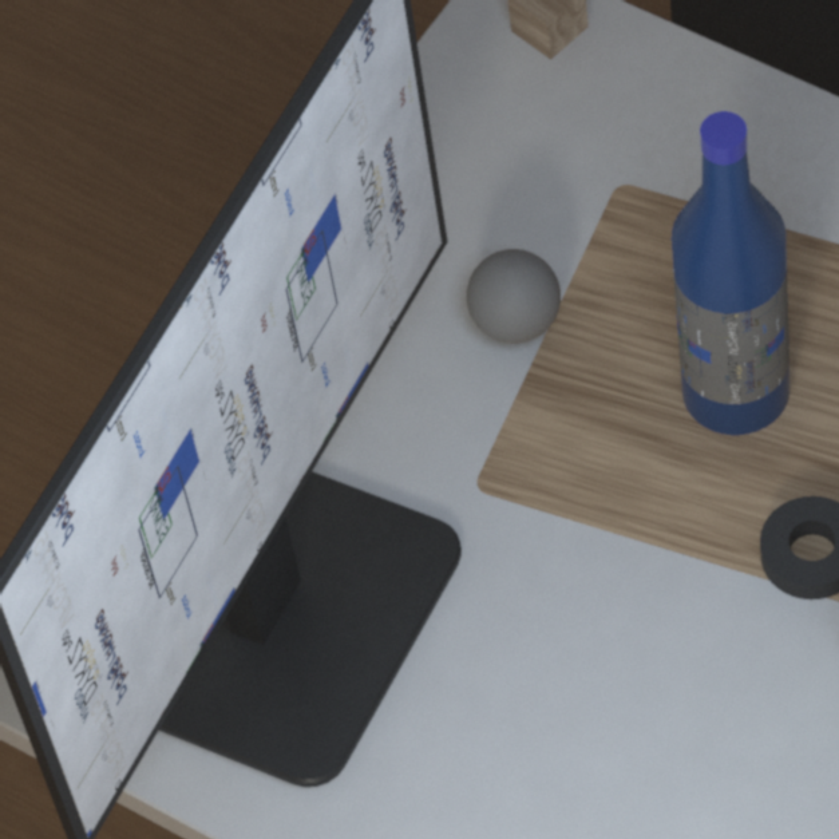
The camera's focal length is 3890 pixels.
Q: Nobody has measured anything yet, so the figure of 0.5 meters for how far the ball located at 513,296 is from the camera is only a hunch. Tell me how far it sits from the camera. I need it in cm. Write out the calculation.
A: Physical span: about 6.5 cm
Edges: (466, 296), (560, 296)
Apparent span = 560 - 466 = 94 px
Distance from the camera = focal length * physical span / apparent span = 3890 * 6.5 / 94 = 269.0 cm
